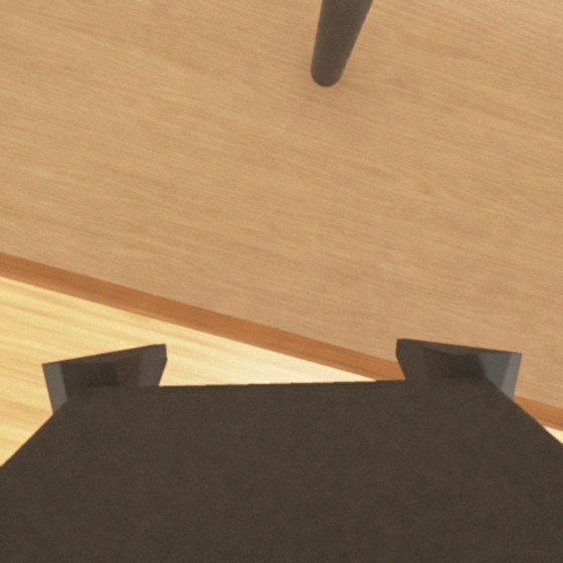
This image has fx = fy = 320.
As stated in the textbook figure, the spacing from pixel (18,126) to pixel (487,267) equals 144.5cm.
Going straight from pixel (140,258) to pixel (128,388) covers 98.6cm.
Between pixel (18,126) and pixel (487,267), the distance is 144.5cm.
